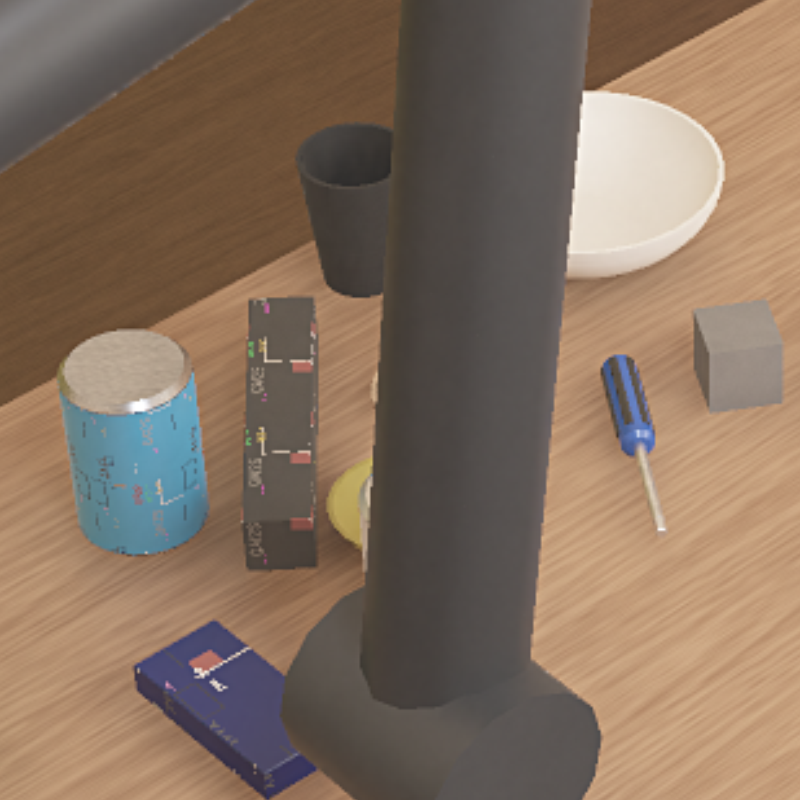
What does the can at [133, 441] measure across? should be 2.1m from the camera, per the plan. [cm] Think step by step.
Depth ≈ 209.6 cm
Endpoints: (68, 452), (201, 433)
Span in the image = √((201 - 68)² + (452 - 433)²) = 134 px
Focal length ≈ 3800 px
Actual span = depth · span in the image / focal length = 209.6 · 134 / 3800 = 7.4 cm
